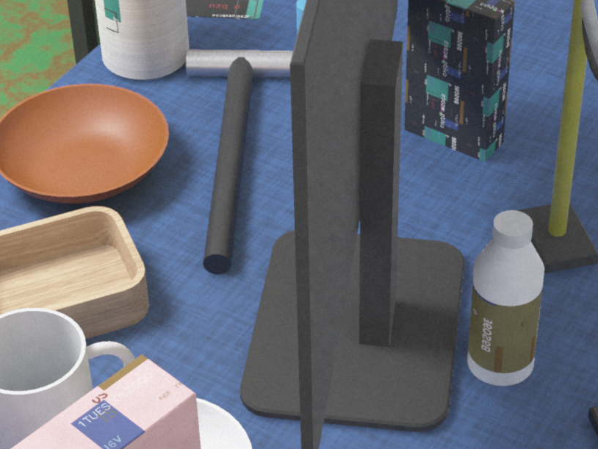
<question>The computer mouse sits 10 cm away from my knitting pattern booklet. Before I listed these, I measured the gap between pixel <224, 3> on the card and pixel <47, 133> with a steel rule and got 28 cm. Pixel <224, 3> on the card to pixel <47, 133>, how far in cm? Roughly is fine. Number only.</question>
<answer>28</answer>
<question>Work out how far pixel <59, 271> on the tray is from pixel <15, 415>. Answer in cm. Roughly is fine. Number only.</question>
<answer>23</answer>
